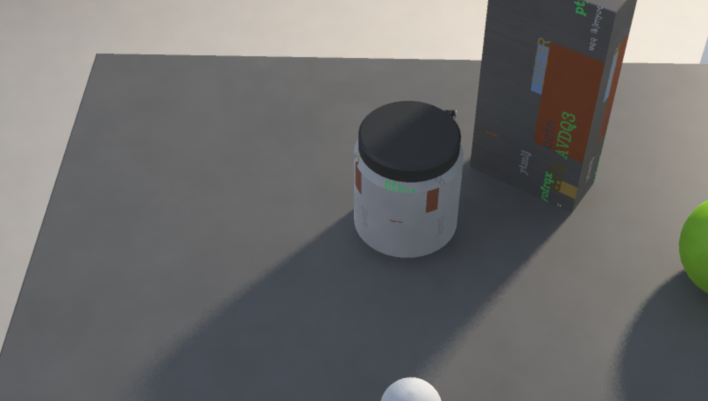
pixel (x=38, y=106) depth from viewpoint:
187 cm
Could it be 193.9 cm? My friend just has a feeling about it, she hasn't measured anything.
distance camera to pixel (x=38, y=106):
187 cm
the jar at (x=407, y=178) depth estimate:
70.6 cm
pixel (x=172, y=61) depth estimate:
92.9 cm
